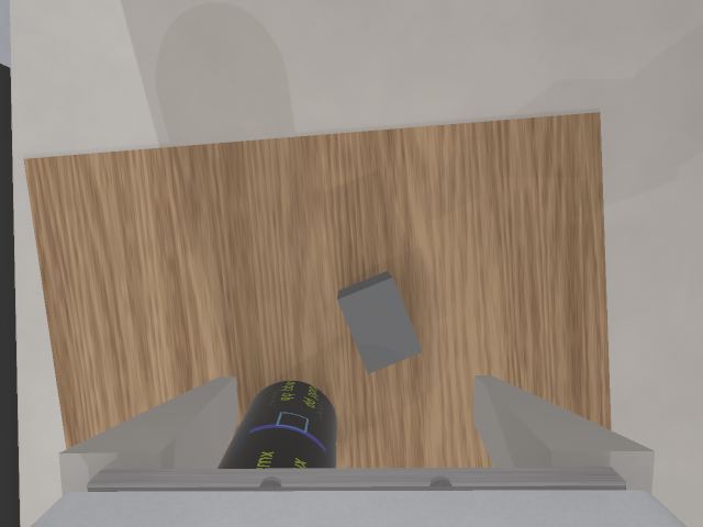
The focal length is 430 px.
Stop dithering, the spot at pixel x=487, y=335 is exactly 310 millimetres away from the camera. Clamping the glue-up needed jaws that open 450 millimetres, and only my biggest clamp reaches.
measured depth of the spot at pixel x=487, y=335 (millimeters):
310
